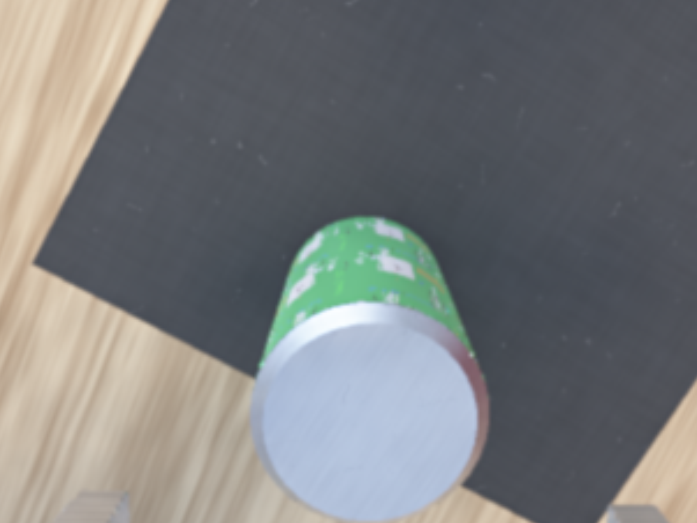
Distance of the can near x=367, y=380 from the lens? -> 19.9 cm
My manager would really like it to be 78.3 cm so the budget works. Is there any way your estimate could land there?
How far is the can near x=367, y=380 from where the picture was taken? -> 19.9 cm
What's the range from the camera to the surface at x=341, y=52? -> 29.4 cm
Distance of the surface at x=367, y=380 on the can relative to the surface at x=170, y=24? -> 17.5 cm
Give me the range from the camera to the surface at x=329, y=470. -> 20.6 cm
